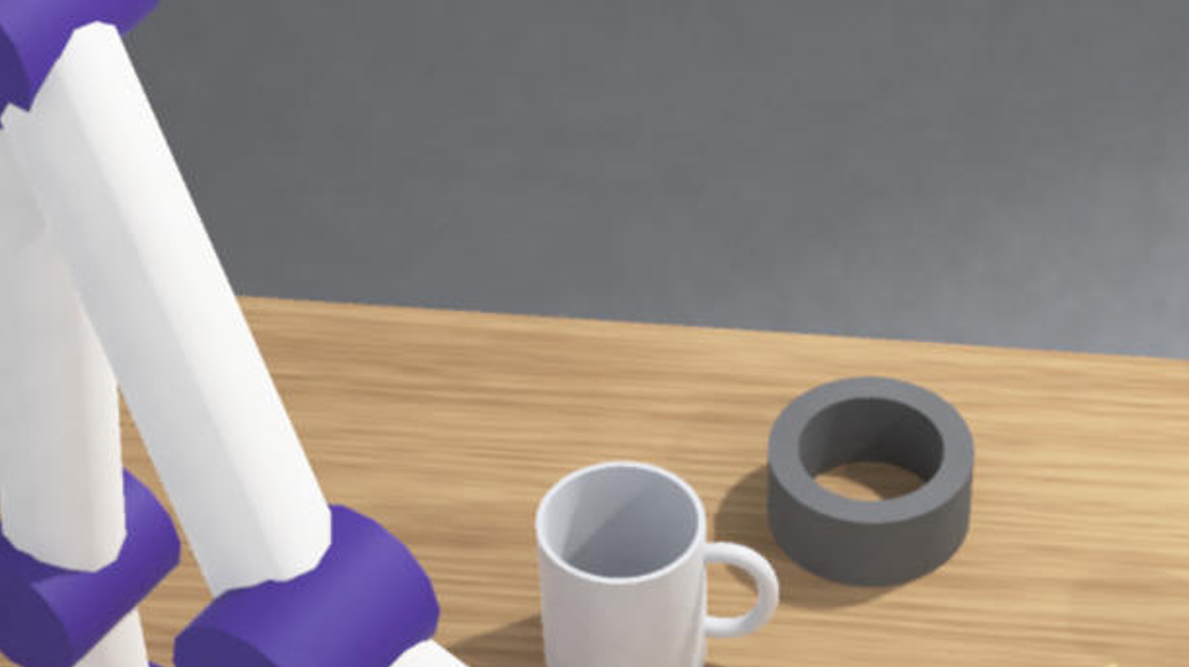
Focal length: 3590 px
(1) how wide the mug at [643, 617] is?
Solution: 0.11 metres
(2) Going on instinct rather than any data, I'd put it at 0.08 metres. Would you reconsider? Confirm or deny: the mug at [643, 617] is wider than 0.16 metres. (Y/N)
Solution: N
